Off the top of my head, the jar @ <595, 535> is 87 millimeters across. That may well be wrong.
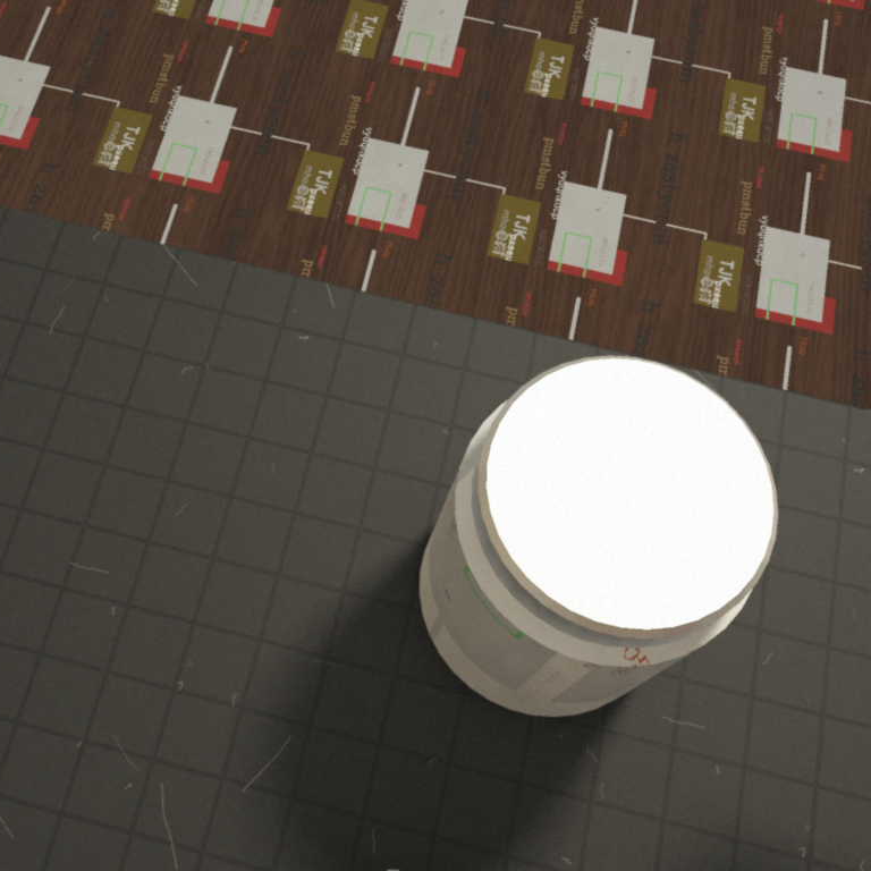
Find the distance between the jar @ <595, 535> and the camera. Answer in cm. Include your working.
Actual size ~ 7.9 cm
Edge pixels: (500, 405), (677, 660)
Size in the image = sqrt((677 - 500)**2 + (660 - 405)**2) = 310 px
Focal length ~ 1170 px
Distance = focal length * actual size / size in the image = 1170 * 7.9 / 310 = 29.8 cm
